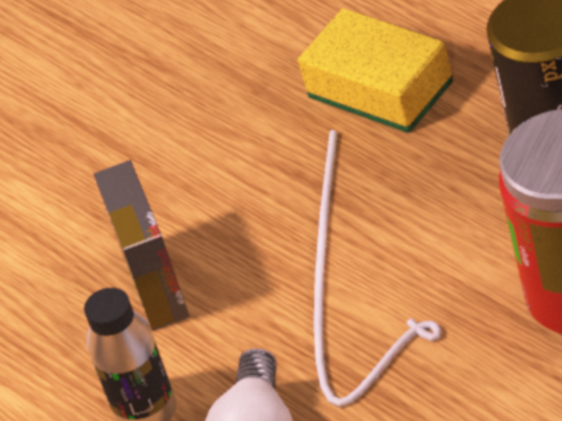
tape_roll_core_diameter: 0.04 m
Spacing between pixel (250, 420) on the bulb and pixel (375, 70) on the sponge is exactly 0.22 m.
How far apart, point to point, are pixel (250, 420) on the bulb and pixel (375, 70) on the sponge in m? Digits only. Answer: 0.22
